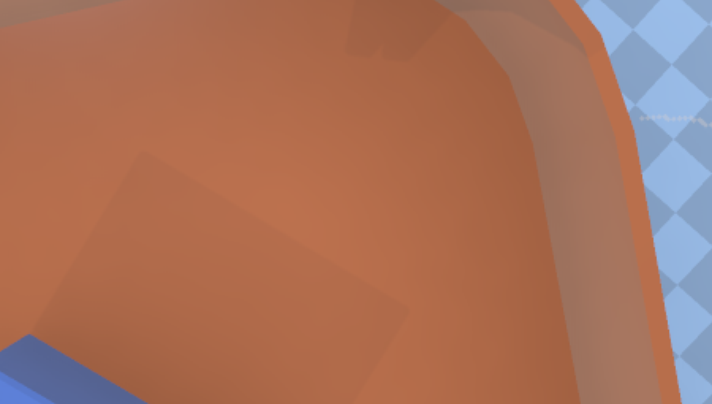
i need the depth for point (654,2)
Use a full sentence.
Measured from the camera, point (654,2) is 0.154 meters away.
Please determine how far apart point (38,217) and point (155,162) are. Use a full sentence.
As the crow flies, point (38,217) to point (155,162) is 0.022 meters.
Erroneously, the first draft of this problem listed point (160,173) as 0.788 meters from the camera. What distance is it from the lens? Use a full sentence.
Point (160,173) has a depth from the camera of 0.147 meters.
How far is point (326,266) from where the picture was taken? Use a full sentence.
The camera is separated from point (326,266) by 0.149 meters.
